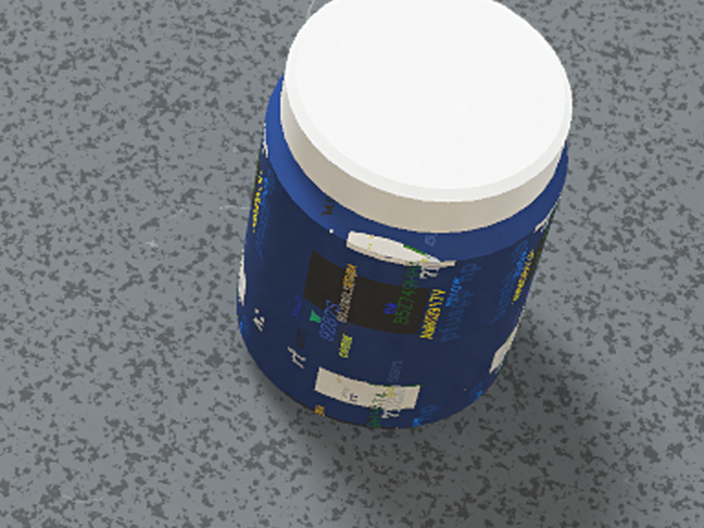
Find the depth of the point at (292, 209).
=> Roughly 0.54 meters.
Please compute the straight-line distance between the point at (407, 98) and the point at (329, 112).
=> Roughly 0.019 meters.
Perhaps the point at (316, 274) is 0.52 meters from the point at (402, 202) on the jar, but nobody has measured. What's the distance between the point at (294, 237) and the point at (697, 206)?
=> Roughly 0.15 meters.
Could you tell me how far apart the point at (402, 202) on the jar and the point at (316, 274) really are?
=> Roughly 0.036 meters.
